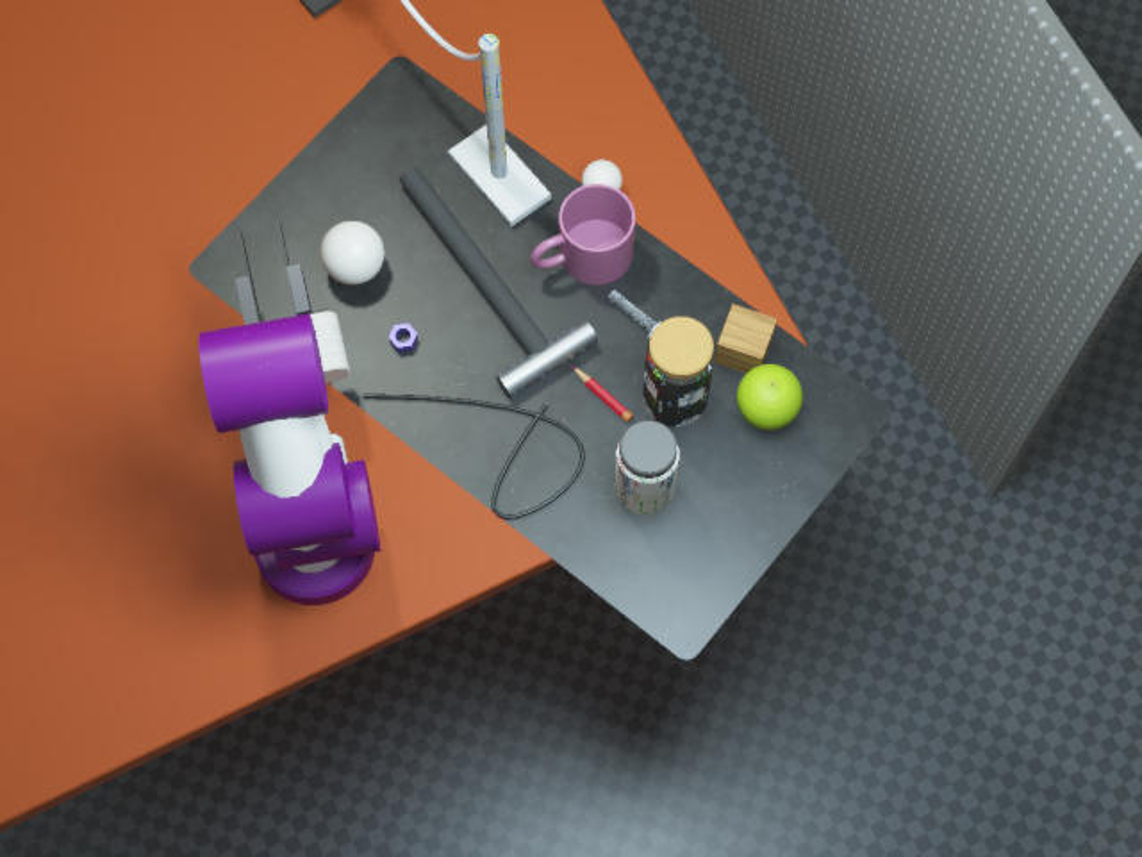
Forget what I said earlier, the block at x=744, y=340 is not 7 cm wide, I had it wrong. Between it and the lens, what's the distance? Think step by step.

Actual size ≈ 4.9 cm
Opposite edges: (721, 332), (767, 347)
Size in pixels = √((767 - 721)² + (347 - 332)²) = 48 px
Focal length ≈ 1920 px
Distance from the camera = focal length × actual size / size in pixels = 1920 × 4.9 / 48 = 196.0 cm
